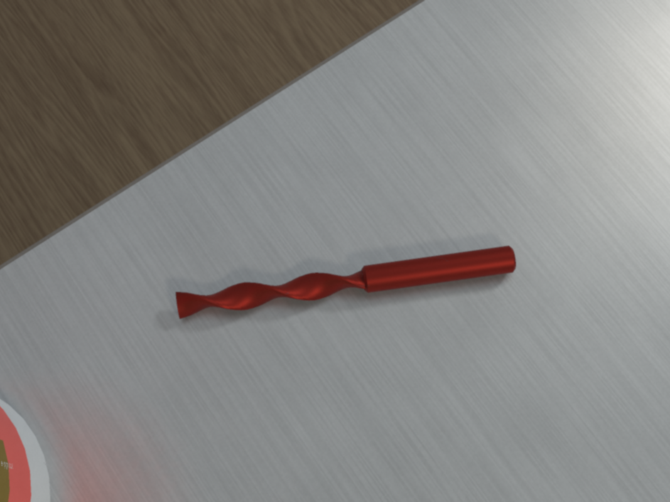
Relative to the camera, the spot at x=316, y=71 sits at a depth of 10.4 inches.
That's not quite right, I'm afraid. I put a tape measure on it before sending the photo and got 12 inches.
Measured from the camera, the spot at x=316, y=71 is 12 inches away.
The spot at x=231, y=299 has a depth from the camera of 10.8 inches.
